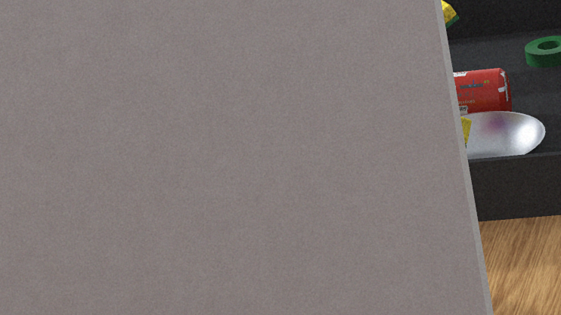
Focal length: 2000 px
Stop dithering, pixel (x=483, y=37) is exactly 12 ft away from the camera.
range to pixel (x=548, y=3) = 11.8 ft
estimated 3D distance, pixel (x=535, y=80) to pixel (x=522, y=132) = 0.9 ft
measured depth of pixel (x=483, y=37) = 12 ft
